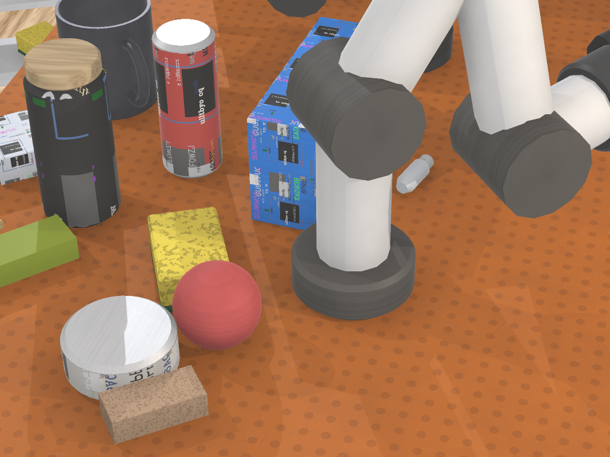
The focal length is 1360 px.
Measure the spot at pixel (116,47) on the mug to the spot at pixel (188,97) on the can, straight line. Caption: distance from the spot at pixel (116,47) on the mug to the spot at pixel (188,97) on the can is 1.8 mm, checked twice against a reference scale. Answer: That 1.8 mm doesn't fit this picture. I'd estimate 126 mm.
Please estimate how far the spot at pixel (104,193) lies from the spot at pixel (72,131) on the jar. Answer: 71 mm
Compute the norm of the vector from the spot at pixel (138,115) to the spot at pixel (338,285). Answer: 349 mm
